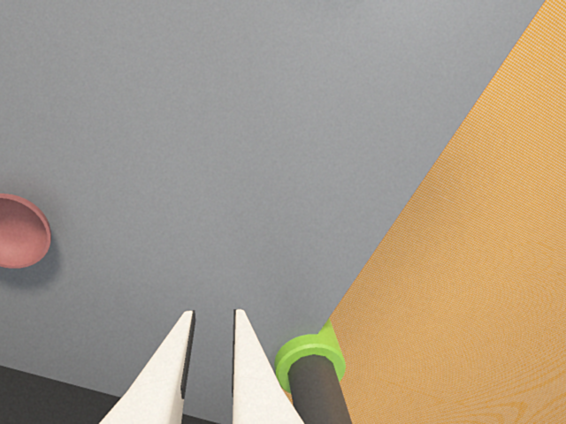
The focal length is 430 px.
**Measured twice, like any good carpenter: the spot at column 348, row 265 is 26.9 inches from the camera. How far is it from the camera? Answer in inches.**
26.9

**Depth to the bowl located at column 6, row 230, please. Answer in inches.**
22.7

